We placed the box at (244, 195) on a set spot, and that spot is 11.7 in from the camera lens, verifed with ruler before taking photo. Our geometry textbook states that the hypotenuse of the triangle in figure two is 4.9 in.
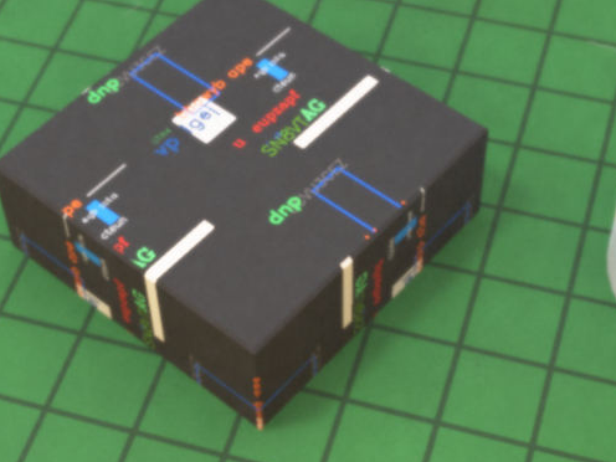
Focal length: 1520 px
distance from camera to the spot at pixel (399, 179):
11.8 in.
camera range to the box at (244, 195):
11.7 in.
